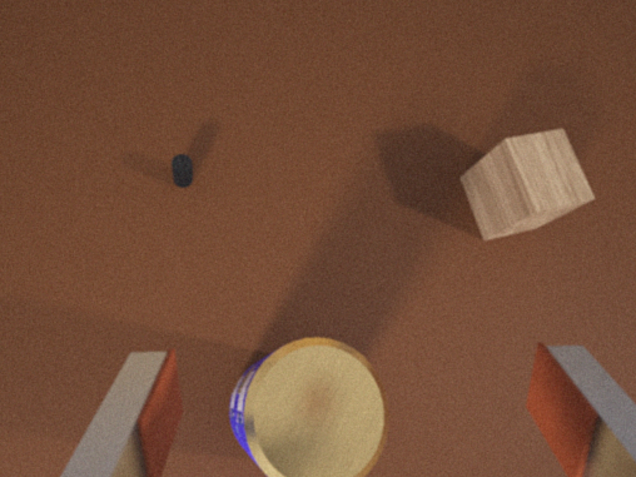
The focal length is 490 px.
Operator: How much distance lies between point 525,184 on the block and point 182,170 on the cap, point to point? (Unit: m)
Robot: It comes to 0.239 m.
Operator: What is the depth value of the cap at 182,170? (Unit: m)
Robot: 0.333 m.
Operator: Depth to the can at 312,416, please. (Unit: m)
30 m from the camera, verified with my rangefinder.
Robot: Roughly 0.212 m. The 30 m figure must have the wrong number or unit.
